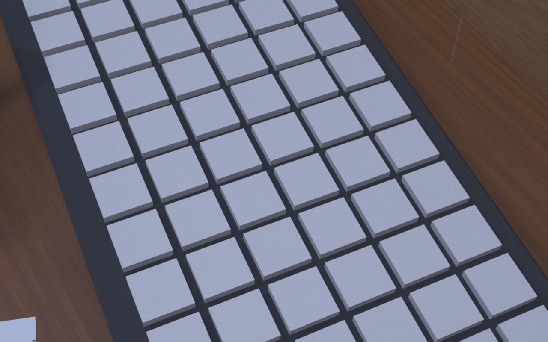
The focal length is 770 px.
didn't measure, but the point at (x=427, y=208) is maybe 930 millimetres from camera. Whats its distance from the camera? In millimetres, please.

247 millimetres

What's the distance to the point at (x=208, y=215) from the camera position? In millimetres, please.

242 millimetres

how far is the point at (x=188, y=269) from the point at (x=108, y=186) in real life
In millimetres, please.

39 millimetres

